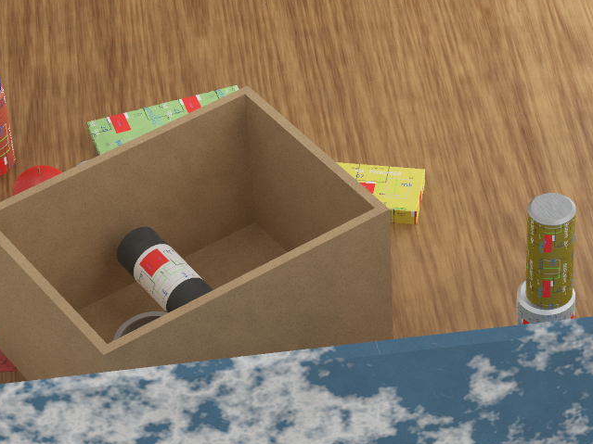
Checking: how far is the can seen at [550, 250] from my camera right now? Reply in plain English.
The depth of the can seen at [550, 250] is 8.7 ft.
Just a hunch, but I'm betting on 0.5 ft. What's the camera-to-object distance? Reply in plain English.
Measured from the camera, the can seen at [550, 250] is 8.7 ft away.
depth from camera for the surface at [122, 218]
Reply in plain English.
Relative to the camera, the surface at [122, 218] sits at a depth of 10 ft.
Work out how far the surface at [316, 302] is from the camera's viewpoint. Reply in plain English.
Measured from the camera, the surface at [316, 302] is 9.5 ft away.
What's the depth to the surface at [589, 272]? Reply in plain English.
The camera is separated from the surface at [589, 272] by 10.2 ft.
